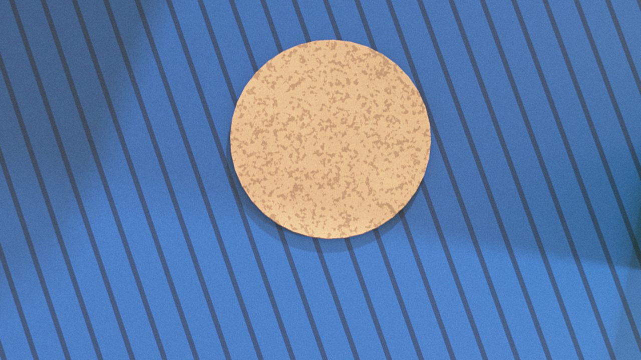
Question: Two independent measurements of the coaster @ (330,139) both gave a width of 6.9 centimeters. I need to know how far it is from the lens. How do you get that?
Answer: Real size = 6.9 cm (your figure)
Edges: (241, 94), (419, 183)
Size in the image = √((419 − 241)² + (183 − 94)²) = 199 px
Focal length ≈ 1820 px
Depth = focal length × real size ÷ size in the image = 1820 × 6.9 ÷ 199 = 63.1 cm
